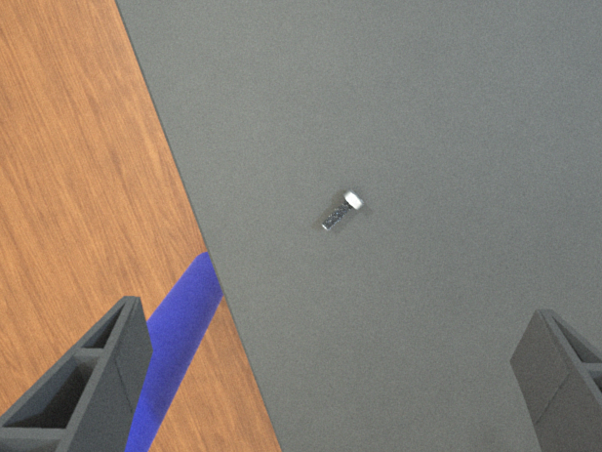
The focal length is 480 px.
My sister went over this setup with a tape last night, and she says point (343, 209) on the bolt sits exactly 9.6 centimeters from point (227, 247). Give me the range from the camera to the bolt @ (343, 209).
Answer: 35.5 centimeters
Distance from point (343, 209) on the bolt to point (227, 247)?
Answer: 9.6 centimeters
